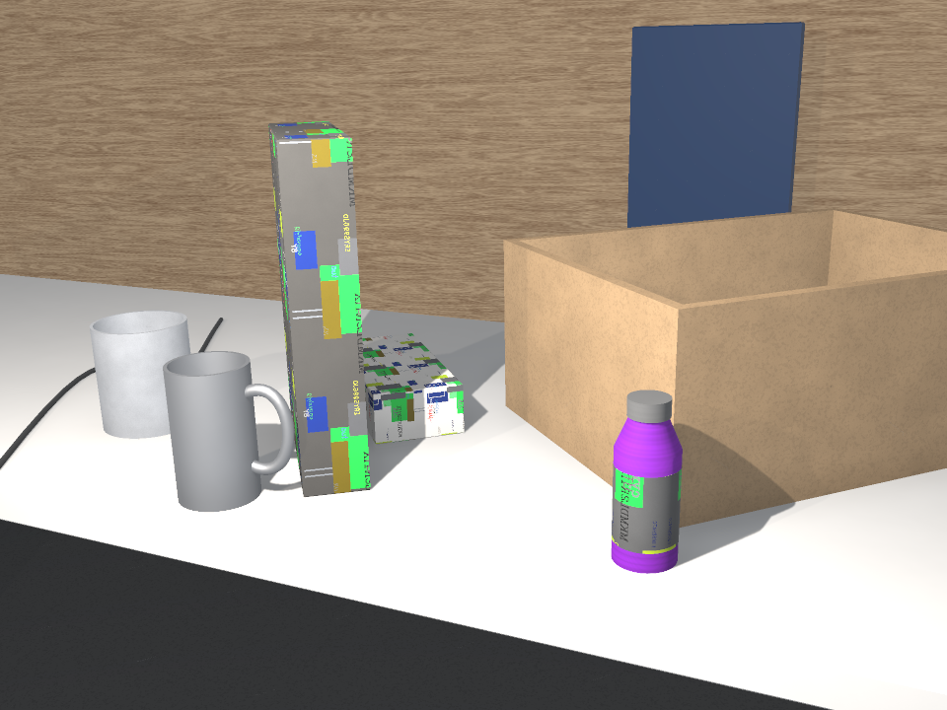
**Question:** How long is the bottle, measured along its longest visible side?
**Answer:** The true length of the bottle, not its pixel size, is 0.126 m.

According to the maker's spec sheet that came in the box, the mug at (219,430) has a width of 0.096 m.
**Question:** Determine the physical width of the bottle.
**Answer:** The bottle has a width of 0.046 m.

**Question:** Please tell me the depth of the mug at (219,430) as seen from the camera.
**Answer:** The z-distance from the camera to the mug at (219,430) is 0.781 m.

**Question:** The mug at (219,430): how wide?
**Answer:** Measured across, the mug at (219,430) comes to 0.096 m.

